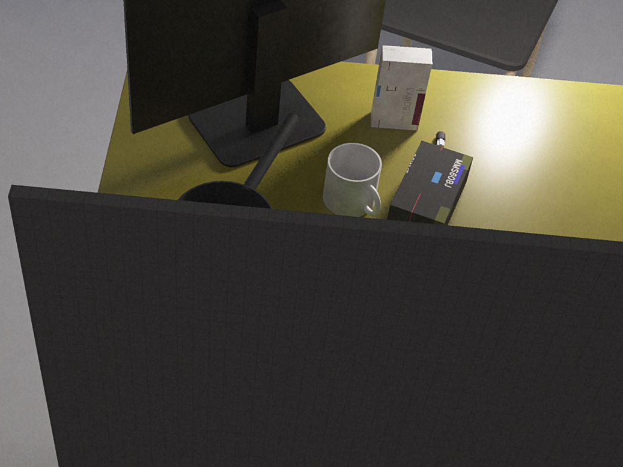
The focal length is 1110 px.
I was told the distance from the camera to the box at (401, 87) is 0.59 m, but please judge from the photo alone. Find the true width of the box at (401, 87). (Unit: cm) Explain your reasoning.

Distance ≈ 199.5 cm
Edge pixels: (375, 83), (425, 92)
Span in the image = sqrt((425 - 375)^2 + (92 - 83)^2) = 51 px
Physical span = distance * span in the image / focal length = 199.5 * 51 / 1110 = 9.2 cm
